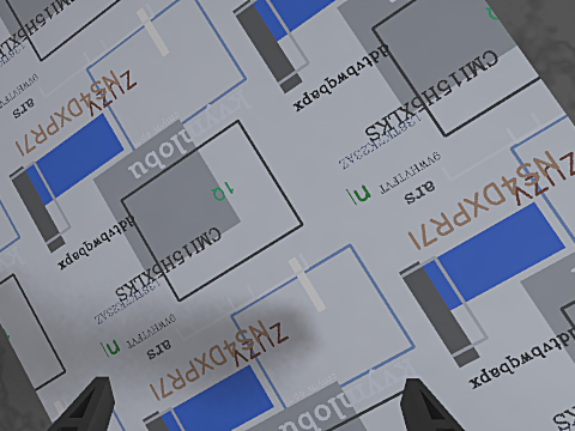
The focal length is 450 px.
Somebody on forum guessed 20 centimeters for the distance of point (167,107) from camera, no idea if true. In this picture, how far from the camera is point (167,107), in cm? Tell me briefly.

Depth: 16.1 centimeters.

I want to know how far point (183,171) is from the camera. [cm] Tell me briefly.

Close to 16 centimeters.

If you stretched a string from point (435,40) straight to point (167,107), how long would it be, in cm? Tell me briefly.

9.4 centimeters

